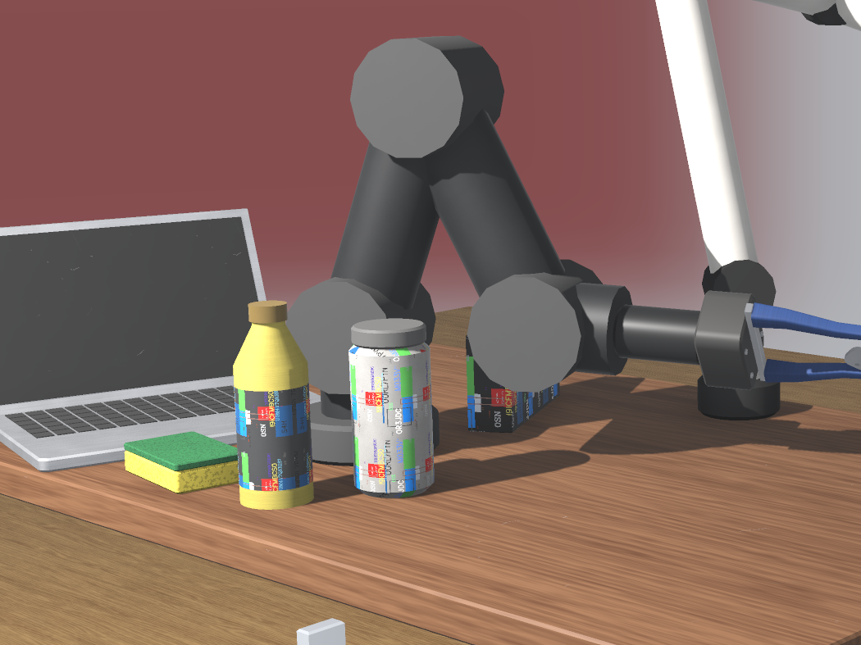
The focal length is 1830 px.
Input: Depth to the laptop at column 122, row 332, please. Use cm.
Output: 181
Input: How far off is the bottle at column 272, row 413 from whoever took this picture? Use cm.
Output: 142
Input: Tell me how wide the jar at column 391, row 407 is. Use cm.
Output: 6
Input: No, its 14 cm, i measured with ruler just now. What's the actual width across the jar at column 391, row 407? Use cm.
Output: 14
